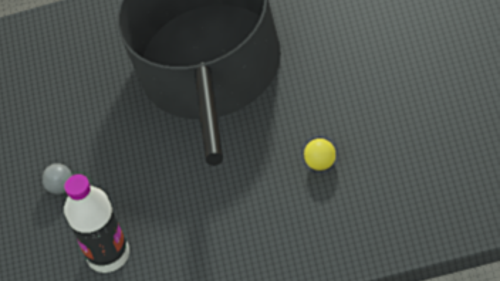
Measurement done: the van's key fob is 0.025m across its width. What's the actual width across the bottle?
0.05m

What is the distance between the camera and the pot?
2.96m

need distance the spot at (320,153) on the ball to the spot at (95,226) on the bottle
0.3m

